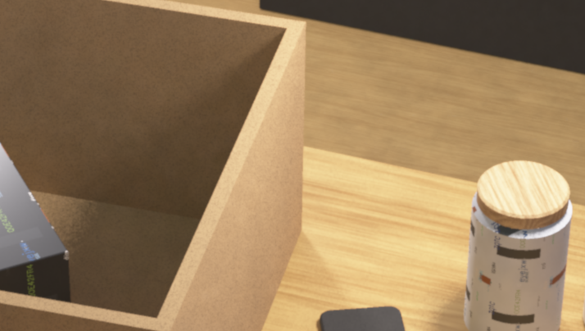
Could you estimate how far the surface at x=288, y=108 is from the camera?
2.1 m.
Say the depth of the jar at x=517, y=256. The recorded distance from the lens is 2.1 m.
2.1 m.
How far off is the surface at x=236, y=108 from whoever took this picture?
2.22 m.
